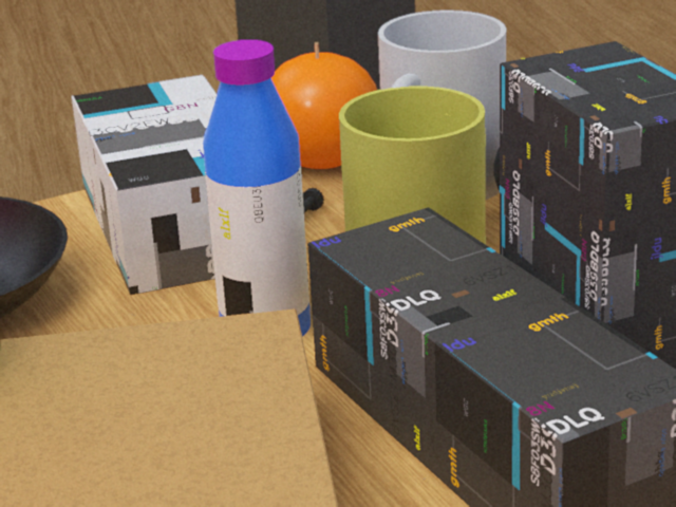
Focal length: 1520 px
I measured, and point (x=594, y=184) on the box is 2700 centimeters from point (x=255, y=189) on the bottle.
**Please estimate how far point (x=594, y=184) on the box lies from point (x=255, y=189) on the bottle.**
That 2700 centimeters doesn't fit this picture. I'd estimate 18.9 centimeters.

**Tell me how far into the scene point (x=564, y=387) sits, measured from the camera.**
Roughly 63.2 centimeters from the viewpoint.

